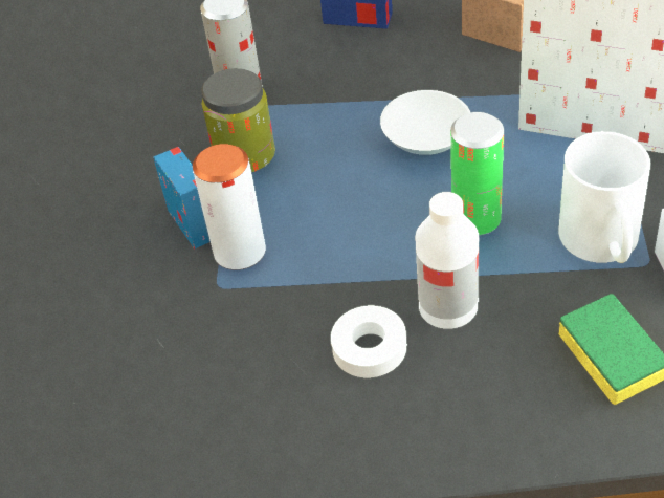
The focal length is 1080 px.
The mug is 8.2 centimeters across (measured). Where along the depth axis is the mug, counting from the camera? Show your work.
Real size = 8.2 cm (from the question)
Edges: (561, 193), (643, 201)
Size in pixels = sqrt((643 - 561)**2 + (201 - 193)**2) = 82 px
Depth = focal length * real size / size in pixels = 1080 * 8.2 / 82 = 108.0 cm
